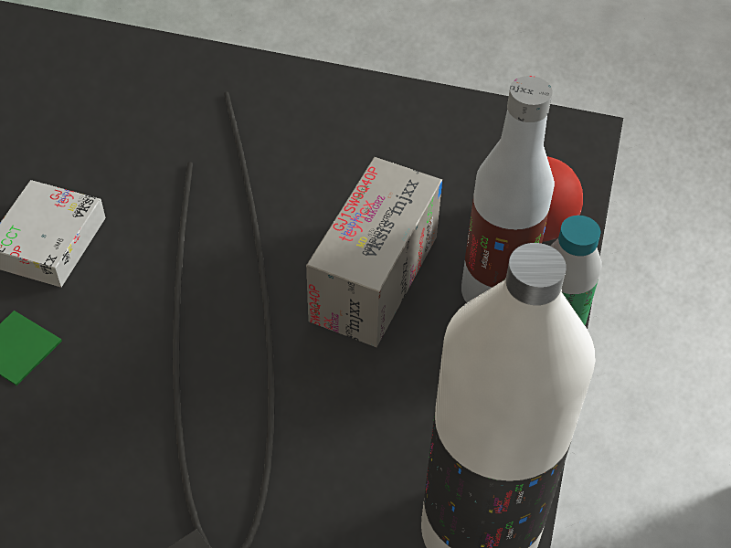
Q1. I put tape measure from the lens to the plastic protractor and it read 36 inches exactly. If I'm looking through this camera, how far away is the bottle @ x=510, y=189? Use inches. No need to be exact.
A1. ~33 inches

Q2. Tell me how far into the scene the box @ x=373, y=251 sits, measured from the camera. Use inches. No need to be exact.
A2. ~35 inches

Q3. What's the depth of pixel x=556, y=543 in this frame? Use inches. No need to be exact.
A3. ~60 inches

